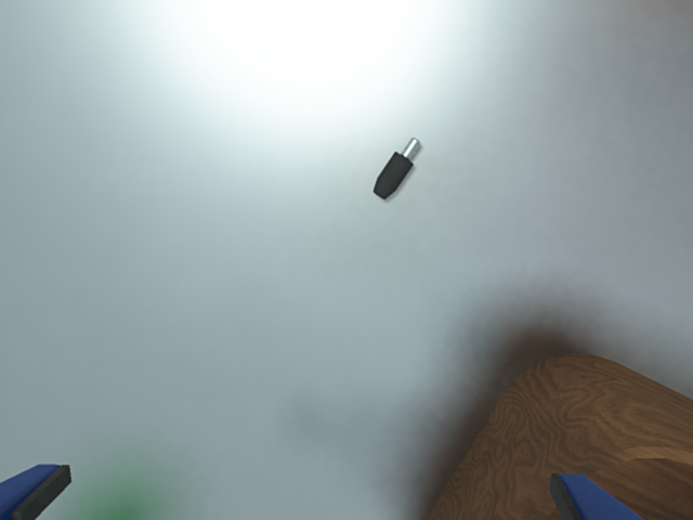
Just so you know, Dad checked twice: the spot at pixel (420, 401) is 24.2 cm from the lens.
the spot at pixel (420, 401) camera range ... 24.2 cm
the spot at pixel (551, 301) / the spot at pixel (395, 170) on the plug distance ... 9.1 cm
